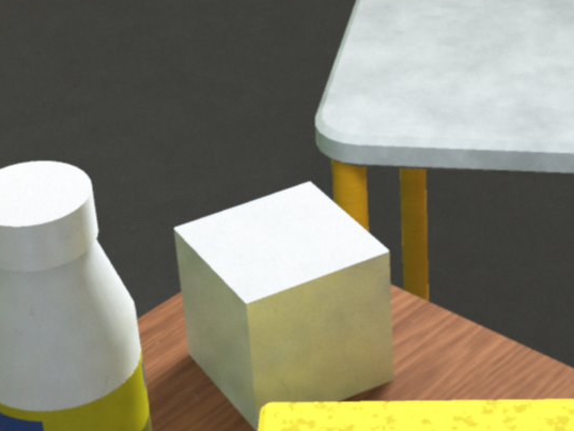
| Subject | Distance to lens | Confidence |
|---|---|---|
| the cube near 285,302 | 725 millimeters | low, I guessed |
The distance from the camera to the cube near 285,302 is 514 millimeters.
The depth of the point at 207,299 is 537 millimeters.
